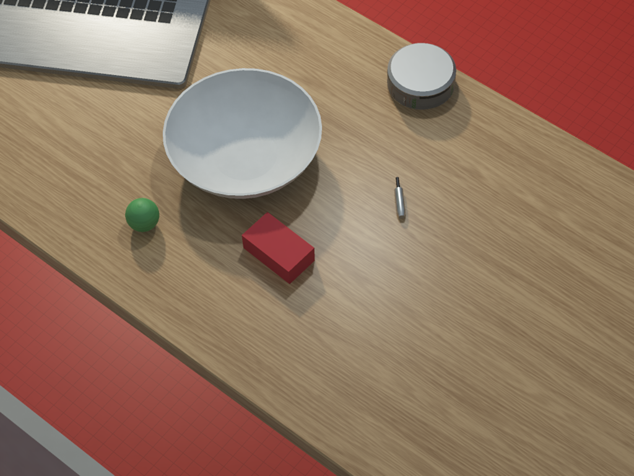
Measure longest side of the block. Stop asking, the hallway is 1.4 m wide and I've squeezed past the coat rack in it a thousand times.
~0.08 m
